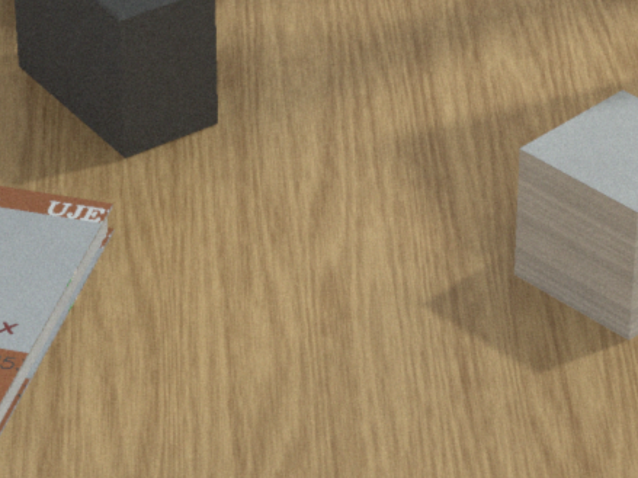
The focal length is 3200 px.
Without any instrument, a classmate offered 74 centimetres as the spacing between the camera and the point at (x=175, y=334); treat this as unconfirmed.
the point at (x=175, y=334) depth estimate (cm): 96
